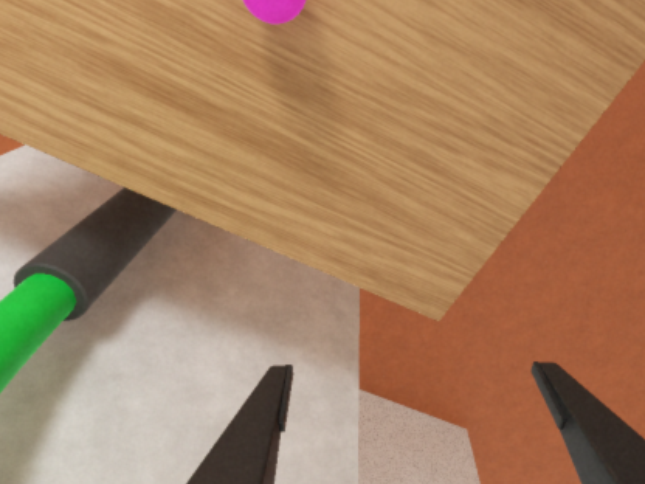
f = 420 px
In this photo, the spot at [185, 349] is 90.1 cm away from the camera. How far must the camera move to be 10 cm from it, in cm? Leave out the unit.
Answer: 80.1
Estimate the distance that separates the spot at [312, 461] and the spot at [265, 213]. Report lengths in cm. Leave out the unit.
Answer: 49.5
